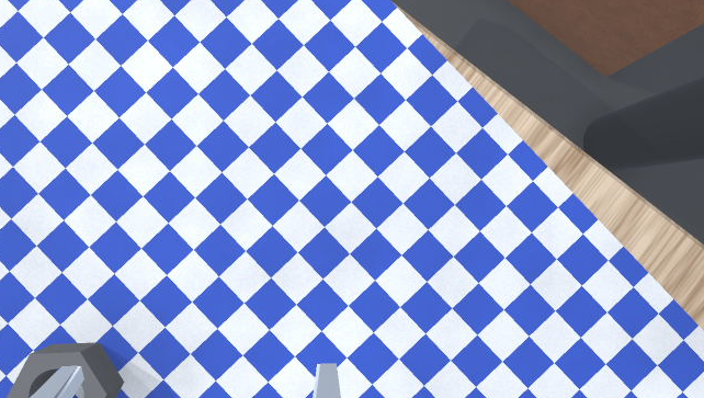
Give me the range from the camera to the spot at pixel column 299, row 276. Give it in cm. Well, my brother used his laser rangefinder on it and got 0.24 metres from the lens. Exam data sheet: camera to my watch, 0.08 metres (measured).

24 cm, going by the figure you gave.

